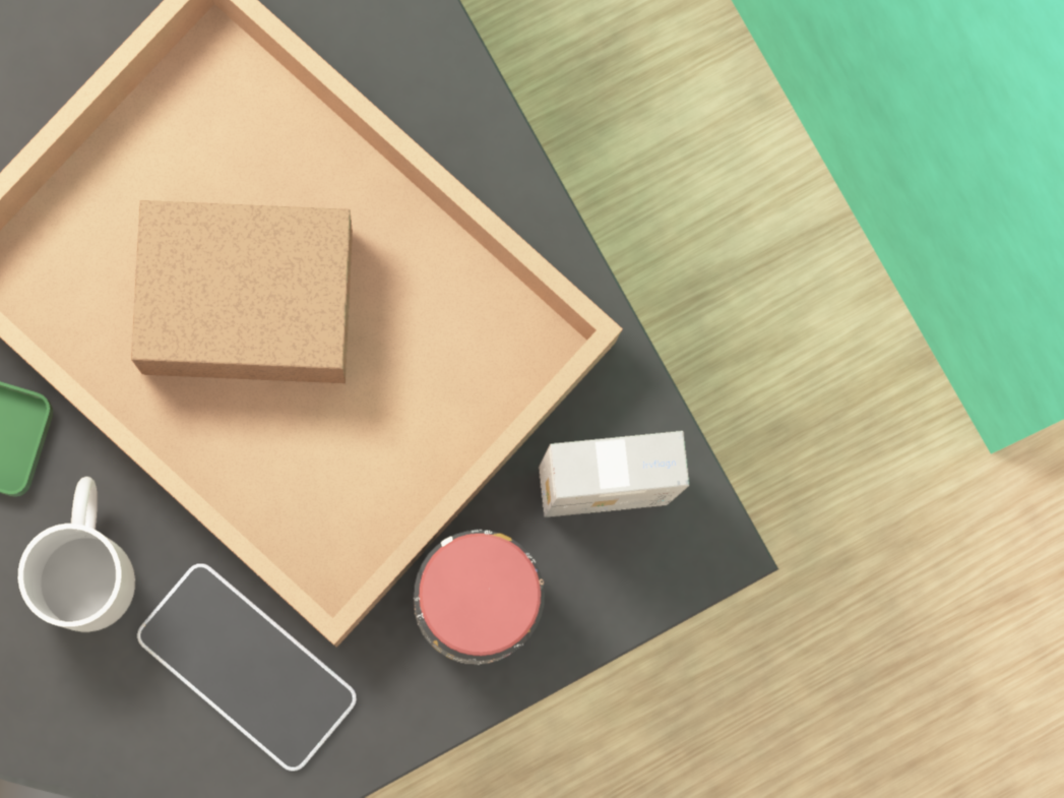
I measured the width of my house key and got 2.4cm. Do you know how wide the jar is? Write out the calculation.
Depth ≈ 202.6 cm
Opposite edges: (414, 596), (544, 596)
Apparent size = 544 - 414 = 130 px
Focal length ≈ 2980 px
Real size = depth · apparent size / focal length = 202.6 · 130 / 2980 = 8.8 cm
